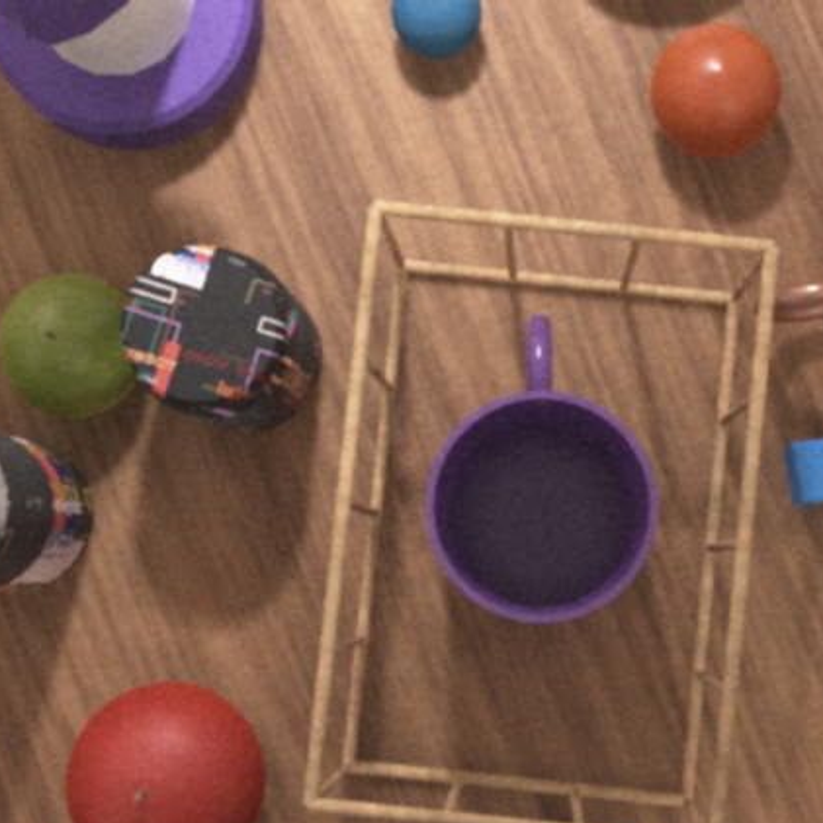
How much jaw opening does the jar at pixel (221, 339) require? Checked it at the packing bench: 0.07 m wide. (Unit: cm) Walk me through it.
True size ≈ 7.0 cm (your figure)
No estimate is needed, so the answer is 7.0 cm.
